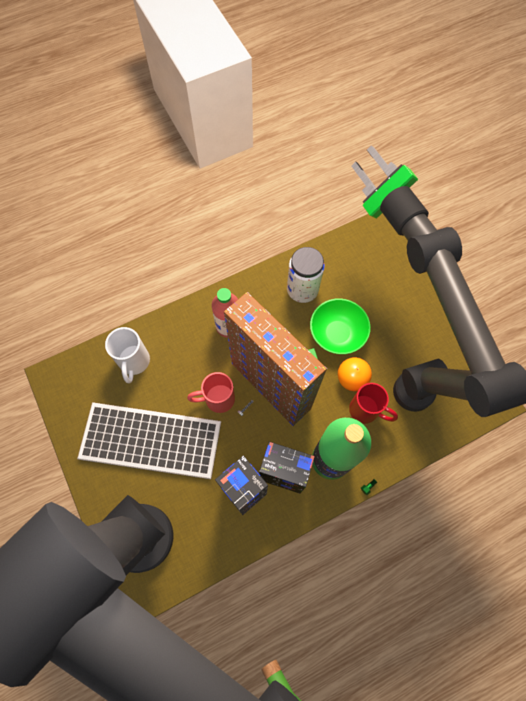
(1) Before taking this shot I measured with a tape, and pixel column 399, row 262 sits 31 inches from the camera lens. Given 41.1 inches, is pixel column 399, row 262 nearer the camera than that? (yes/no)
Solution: yes
